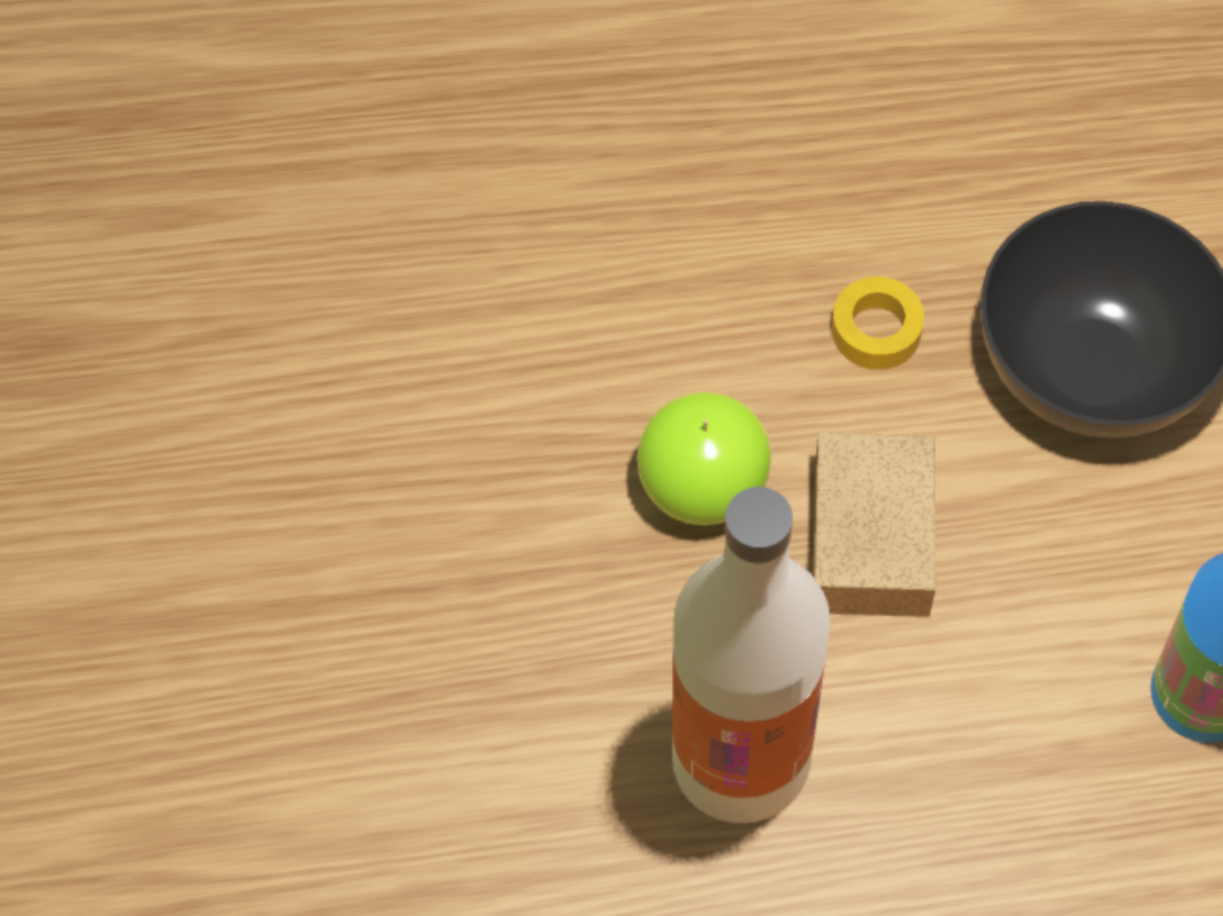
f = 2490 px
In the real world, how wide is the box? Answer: Roughly 0.07 m.
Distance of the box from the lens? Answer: Roughly 1.41 m.
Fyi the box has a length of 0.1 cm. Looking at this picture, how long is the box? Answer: 0.1 cm can't be right. It looks like about 0.1 m.
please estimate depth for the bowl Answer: Roughly 1.54 m.
